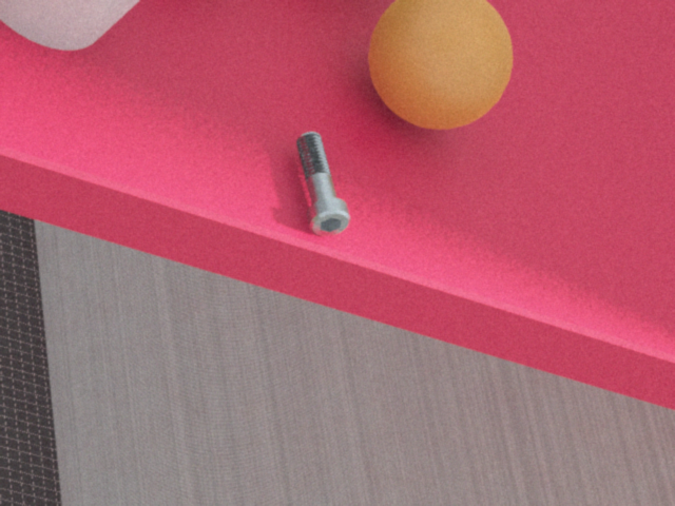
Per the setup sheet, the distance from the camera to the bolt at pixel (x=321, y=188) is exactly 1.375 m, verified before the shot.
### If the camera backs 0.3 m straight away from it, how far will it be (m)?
Going by the figure you gave, it's 1.675 m.

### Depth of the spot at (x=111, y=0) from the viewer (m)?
The depth is 1.321 m.

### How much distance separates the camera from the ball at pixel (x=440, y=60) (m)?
The depth is 1.424 m.

